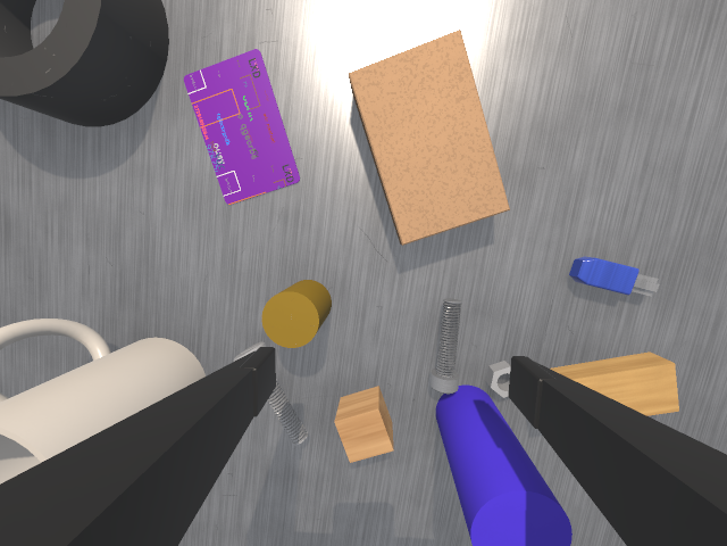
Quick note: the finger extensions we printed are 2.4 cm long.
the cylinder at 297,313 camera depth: 17.3 cm
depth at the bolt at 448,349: 20 cm
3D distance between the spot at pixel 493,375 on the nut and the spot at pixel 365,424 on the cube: 9 cm
